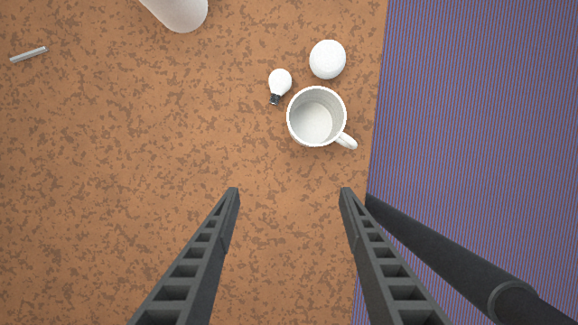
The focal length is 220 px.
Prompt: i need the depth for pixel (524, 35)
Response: 1206 mm

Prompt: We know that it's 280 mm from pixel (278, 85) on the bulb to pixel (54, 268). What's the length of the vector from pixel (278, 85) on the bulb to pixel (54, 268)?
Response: 280 mm

